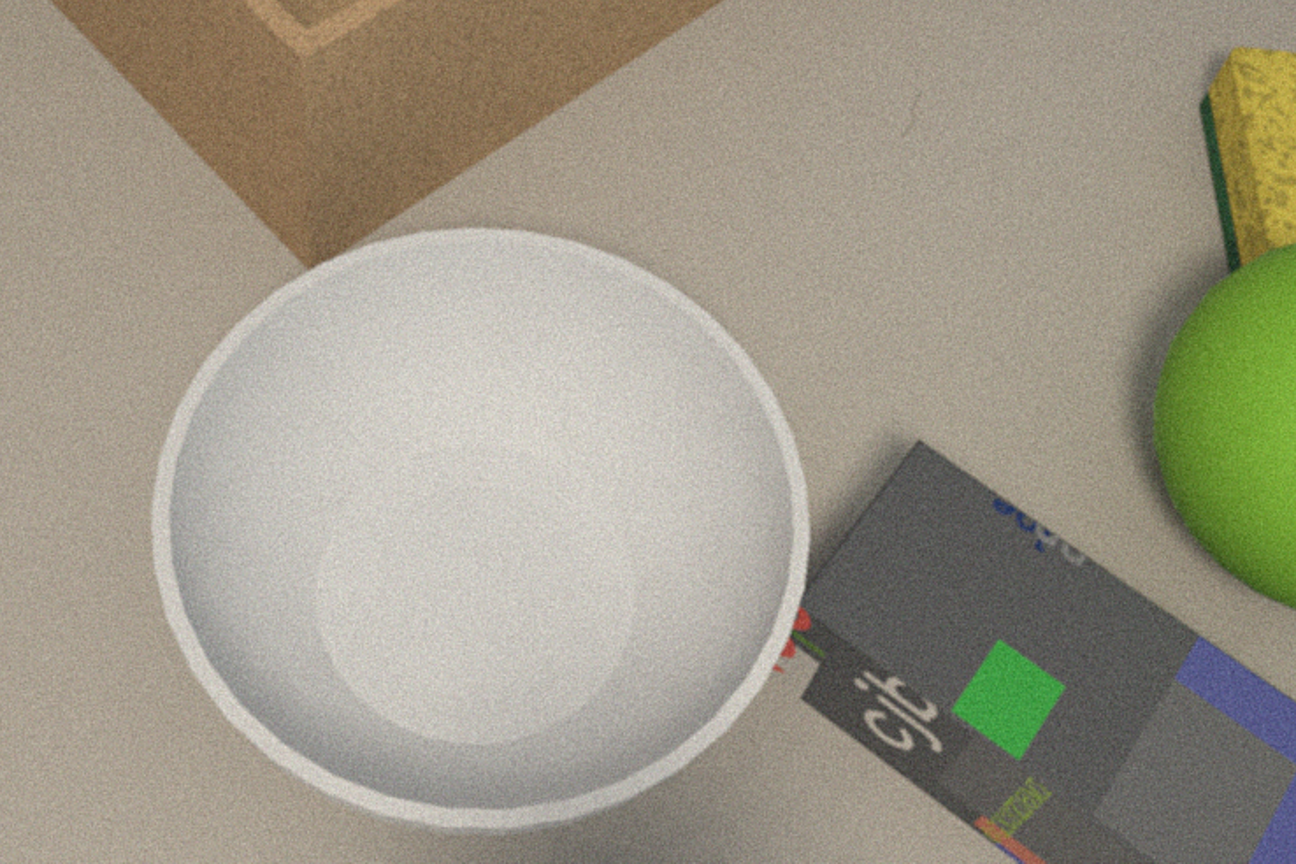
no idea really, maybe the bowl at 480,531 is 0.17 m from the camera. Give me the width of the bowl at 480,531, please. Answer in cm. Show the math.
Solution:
Depth ≈ 32.7 cm
Endpoints: (258, 308), (702, 751)
Size in the image = √((702 - 258)² + (751 - 308)²) = 627 px
Focal length ≈ 1810 px
Real size = depth · size in the image / focal length = 32.7 · 627 / 1810 = 11.3 cm
